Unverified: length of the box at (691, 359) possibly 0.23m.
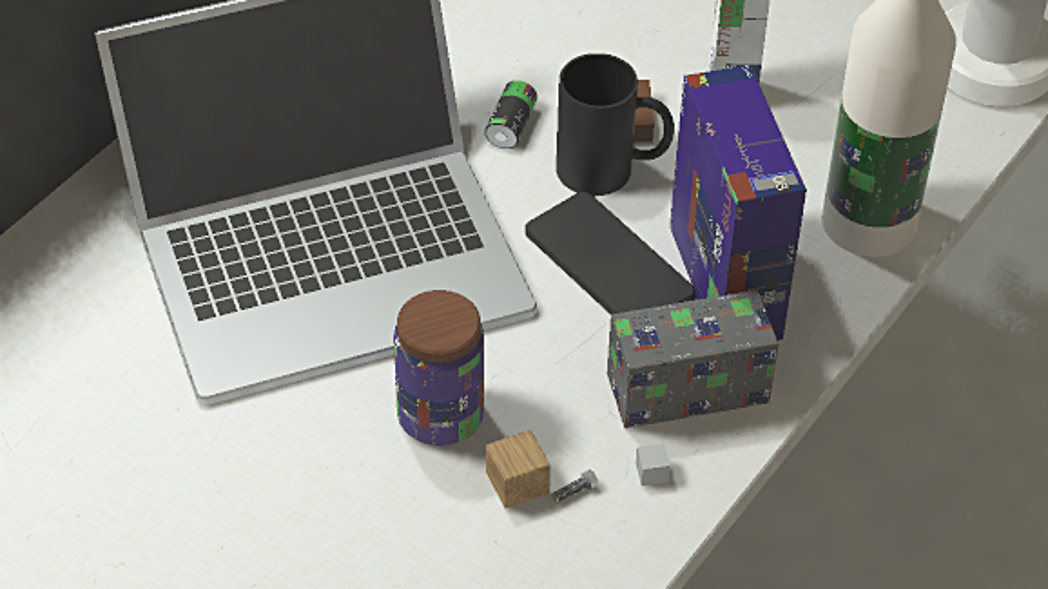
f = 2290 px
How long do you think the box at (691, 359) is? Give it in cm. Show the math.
Depth ≈ 192.2 cm
Endpoints: (607, 373), (777, 344)
Span in the image = sqrt((777 - 607)^2 + (373 - 344)^2) = 172 px
Physical span = depth * span in the image / focal length = 192.2 * 172 / 2290 = 14.4 cm
